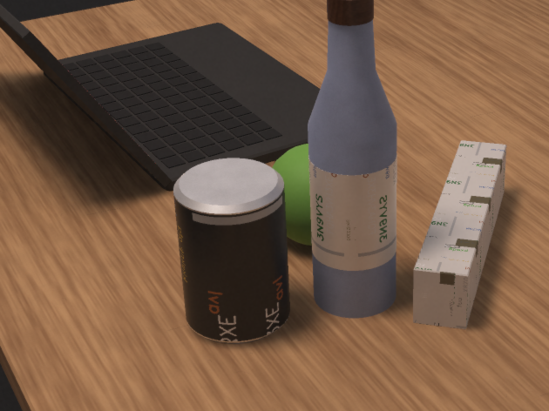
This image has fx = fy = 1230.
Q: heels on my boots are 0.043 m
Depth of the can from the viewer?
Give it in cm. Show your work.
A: True size ≈ 12.7 cm
Opposite edges: (227, 158), (236, 343)
Apparent size = √((236 − 227)² + (343 − 158)²) = 185 px
Distance = focal length × true size / apparent size = 1230 × 12.7 / 185 = 84.4 cm
